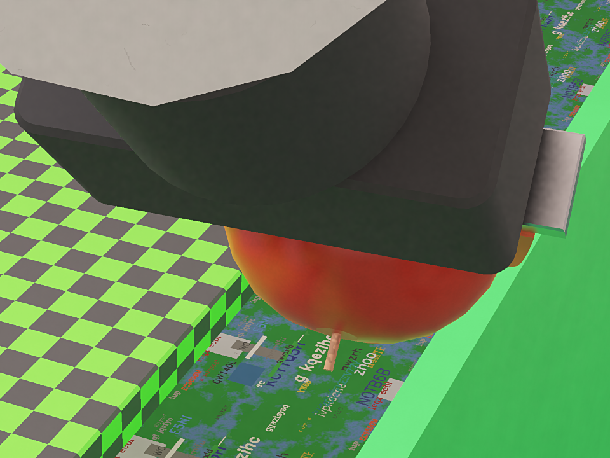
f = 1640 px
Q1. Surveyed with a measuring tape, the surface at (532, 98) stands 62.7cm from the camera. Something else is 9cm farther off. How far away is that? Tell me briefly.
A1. Going by the figure you gave, it's 71.7cm.

